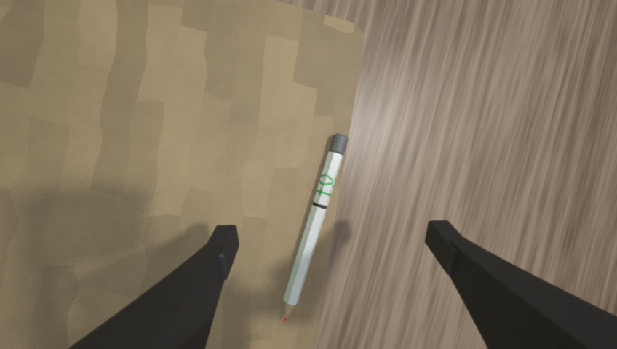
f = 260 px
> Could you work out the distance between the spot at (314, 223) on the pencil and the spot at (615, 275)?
Close to 24 cm.
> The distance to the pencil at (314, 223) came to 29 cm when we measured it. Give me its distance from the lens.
According to the information above, 29 cm.
